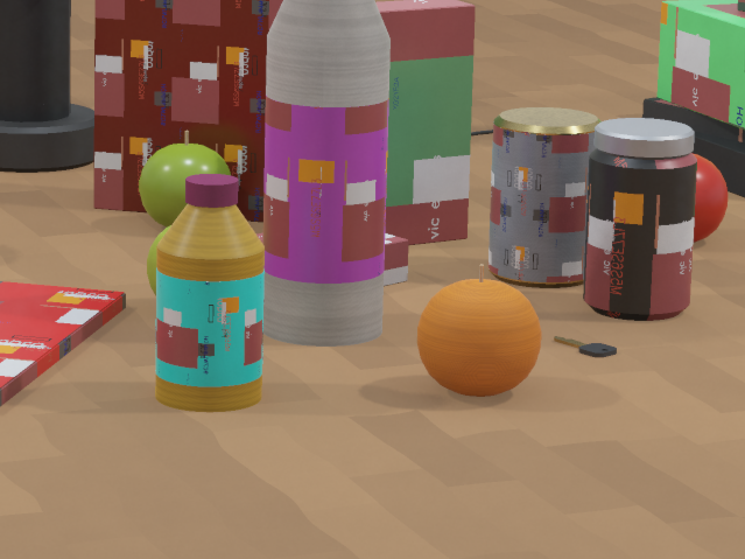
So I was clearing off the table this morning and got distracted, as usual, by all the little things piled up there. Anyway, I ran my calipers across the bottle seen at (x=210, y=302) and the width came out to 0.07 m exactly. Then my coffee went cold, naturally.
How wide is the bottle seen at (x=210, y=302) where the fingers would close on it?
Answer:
0.07 m
